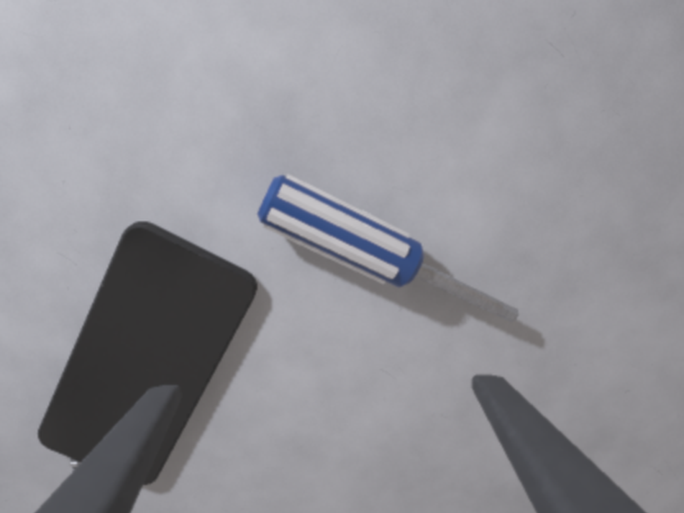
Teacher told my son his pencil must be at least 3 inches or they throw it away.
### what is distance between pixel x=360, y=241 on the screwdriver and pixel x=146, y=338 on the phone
4.8 inches.

